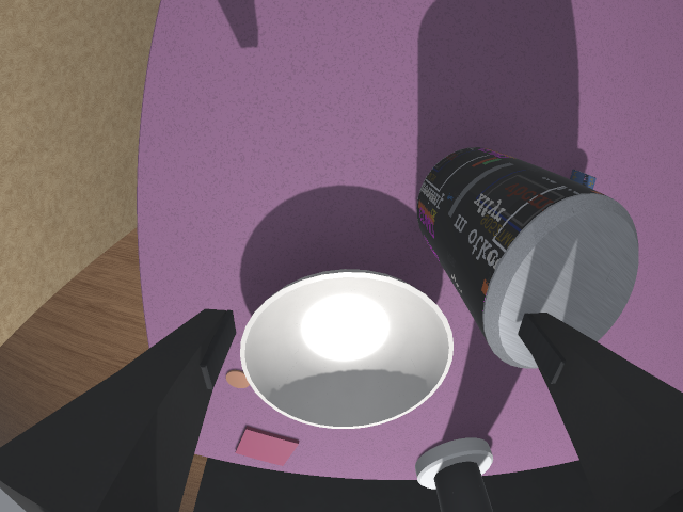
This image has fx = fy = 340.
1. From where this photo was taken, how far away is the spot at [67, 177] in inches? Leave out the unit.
18.4
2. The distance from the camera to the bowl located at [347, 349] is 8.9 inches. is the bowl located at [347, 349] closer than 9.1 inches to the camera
Yep.
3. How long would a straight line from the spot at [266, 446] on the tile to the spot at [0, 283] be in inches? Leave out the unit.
17.8
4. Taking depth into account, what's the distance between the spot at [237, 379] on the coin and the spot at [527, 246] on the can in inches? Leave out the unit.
9
